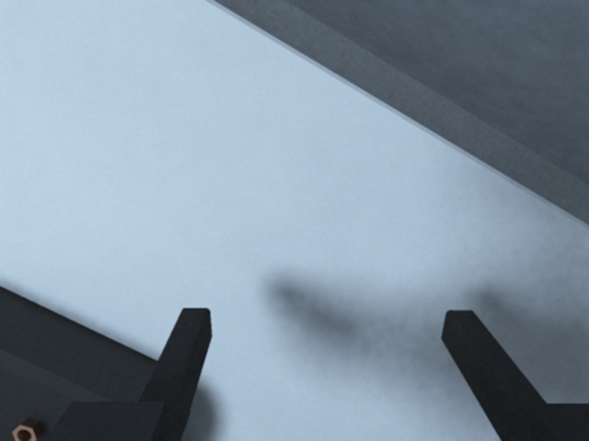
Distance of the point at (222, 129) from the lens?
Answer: 146 mm
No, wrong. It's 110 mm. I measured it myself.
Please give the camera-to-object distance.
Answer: 110 mm
